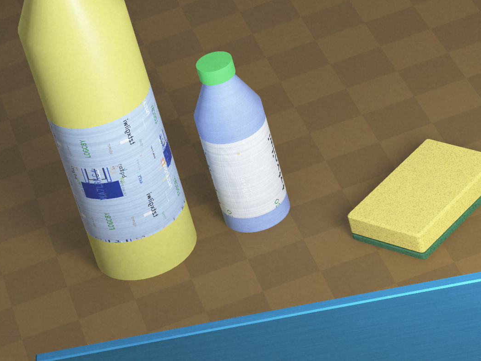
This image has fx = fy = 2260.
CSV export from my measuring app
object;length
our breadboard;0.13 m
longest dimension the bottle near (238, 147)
The longest visible dimension of the bottle near (238, 147) is 0.16 m.

